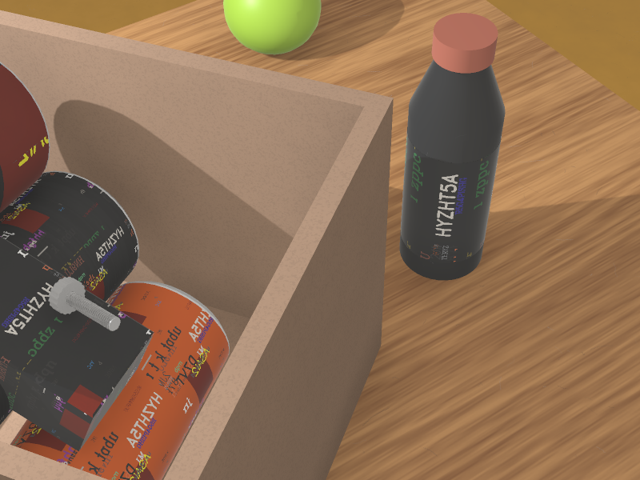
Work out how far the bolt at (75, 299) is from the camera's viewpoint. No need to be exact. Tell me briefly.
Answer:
Roughly 37 centimeters.
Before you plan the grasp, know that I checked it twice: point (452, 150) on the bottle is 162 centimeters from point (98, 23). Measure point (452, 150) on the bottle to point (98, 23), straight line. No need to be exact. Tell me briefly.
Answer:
From what you told me, 162 centimeters.
